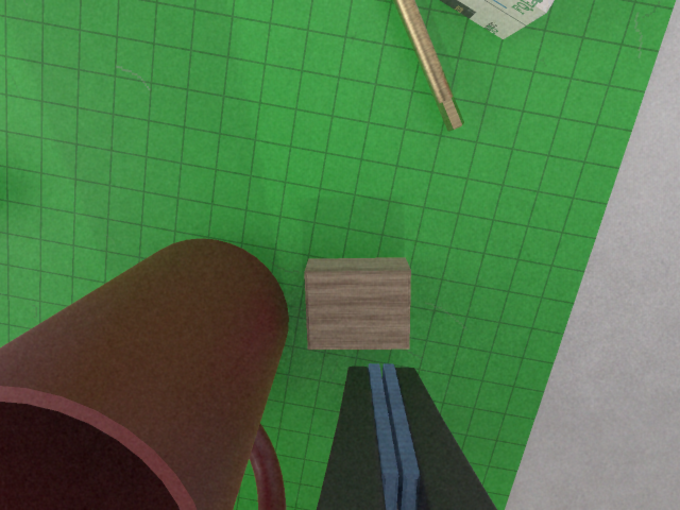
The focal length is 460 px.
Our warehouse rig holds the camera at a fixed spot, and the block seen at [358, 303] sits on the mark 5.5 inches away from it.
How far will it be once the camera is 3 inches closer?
Going by the figure you gave, it's 2.5 inches.
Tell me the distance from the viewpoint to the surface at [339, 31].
5.3 inches from the camera.
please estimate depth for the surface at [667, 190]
Depth: 5.7 inches.
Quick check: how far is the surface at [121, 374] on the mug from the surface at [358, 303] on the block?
It comes to 3.1 inches.
